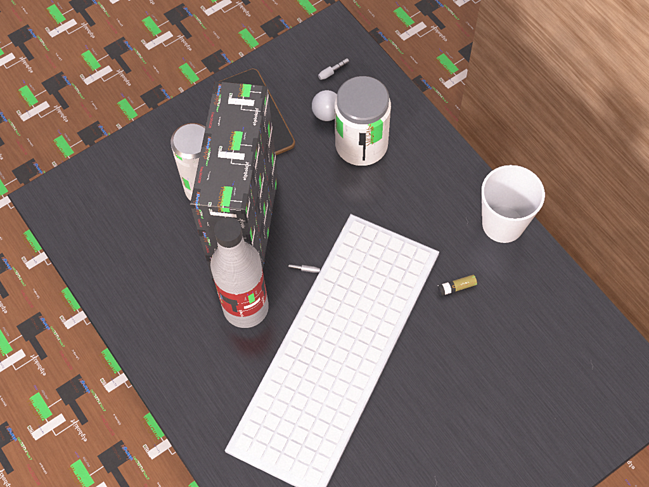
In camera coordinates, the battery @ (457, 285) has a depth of 1336 millimetres.
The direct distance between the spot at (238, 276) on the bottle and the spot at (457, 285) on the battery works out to 308 millimetres.
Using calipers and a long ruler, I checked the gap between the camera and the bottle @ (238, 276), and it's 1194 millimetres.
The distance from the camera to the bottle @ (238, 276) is 1194 millimetres.
